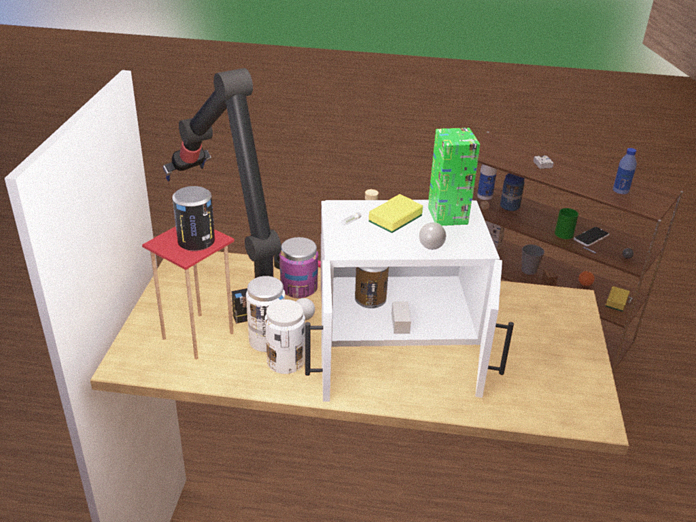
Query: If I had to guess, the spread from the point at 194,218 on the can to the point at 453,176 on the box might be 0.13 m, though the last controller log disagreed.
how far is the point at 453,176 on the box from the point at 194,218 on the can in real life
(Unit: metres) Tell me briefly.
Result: That's roughly 0.53 m.
